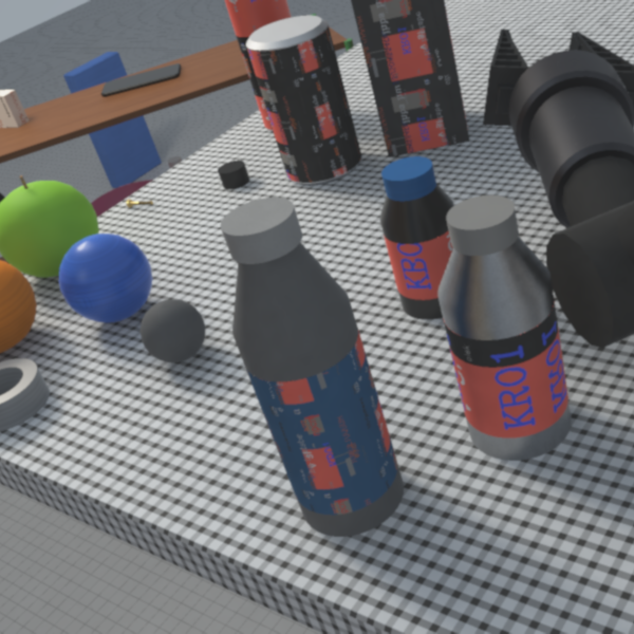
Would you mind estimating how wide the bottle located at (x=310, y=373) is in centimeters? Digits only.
5
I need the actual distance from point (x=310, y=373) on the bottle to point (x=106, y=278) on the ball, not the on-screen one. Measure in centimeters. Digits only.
27.9
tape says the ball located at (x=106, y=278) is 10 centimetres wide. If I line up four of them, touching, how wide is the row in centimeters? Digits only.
40
